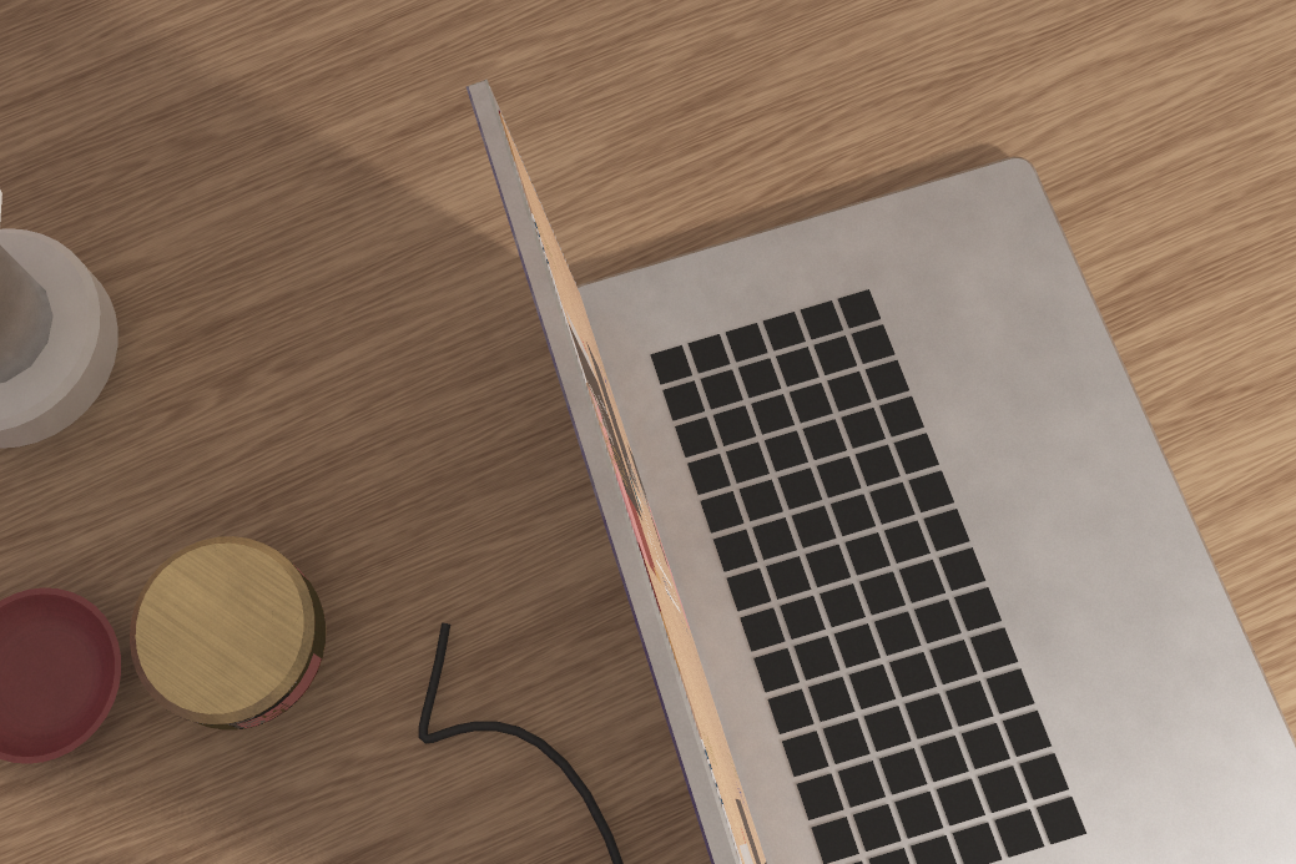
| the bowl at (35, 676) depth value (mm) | 704 |
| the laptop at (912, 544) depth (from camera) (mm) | 685 |
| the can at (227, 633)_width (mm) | 88 |
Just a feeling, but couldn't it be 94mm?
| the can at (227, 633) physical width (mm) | 88 |
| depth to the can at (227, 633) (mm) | 672 |
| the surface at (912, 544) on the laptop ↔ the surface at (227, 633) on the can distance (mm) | 314 |
